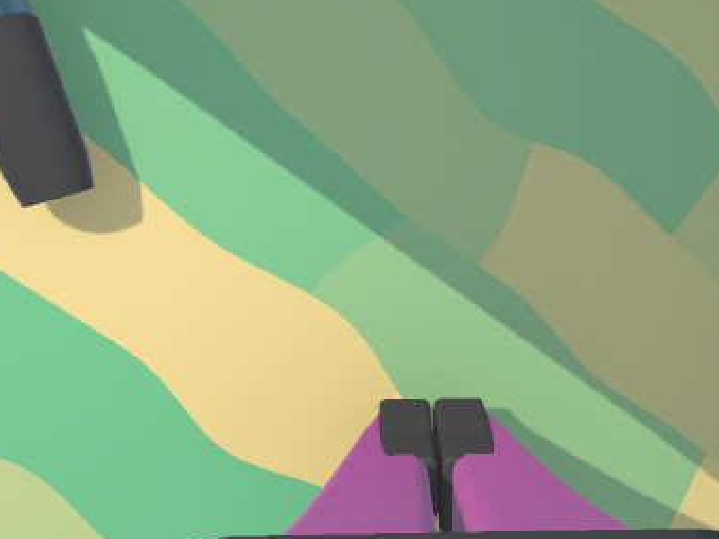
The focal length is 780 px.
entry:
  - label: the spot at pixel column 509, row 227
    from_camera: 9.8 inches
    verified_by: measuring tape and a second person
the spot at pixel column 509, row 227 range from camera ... 9.8 inches
